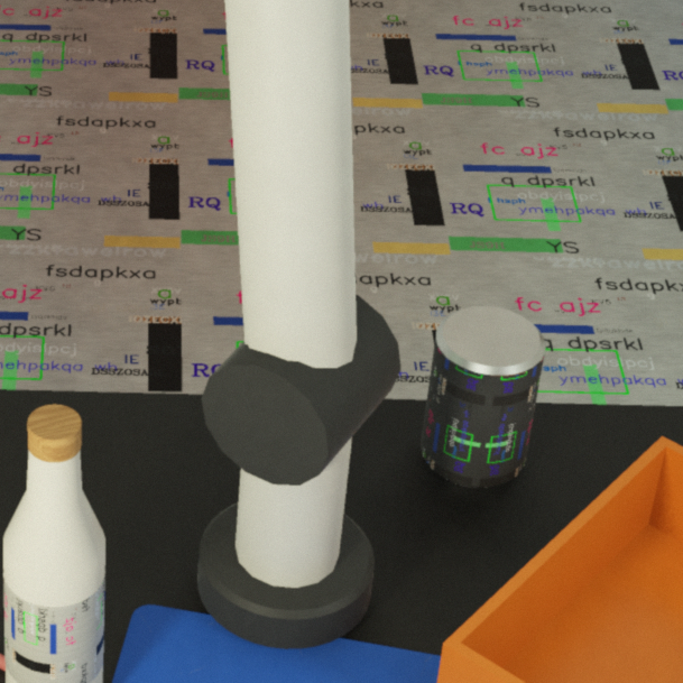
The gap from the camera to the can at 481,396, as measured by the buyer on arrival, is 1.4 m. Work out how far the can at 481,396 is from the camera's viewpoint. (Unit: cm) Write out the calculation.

Distance ≈ 140.0 cm (your figure)
So the depth is 140.0 cm.
